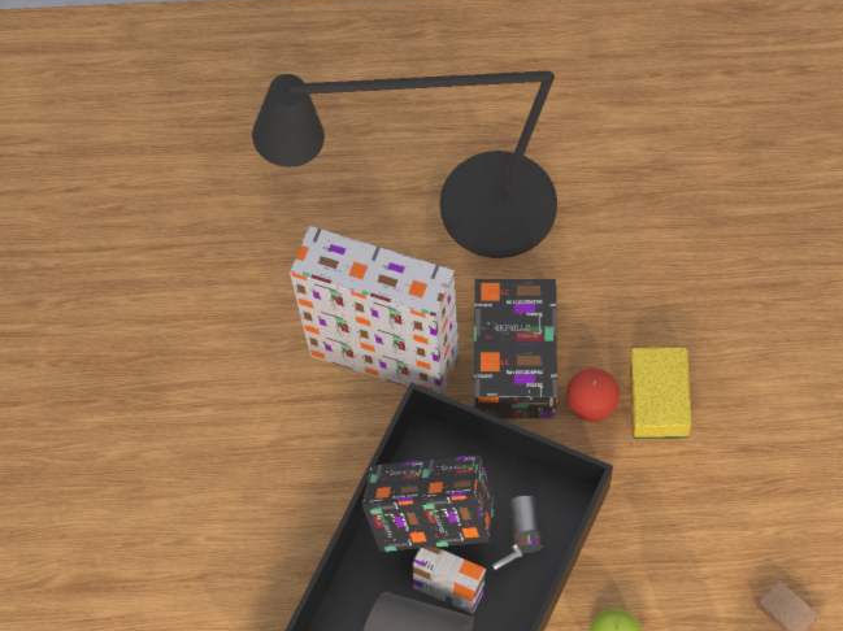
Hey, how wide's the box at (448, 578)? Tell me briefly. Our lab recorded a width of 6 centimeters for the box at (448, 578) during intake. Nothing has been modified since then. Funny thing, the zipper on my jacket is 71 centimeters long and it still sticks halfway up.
Measured across, the box at (448, 578) comes to 6 centimeters.
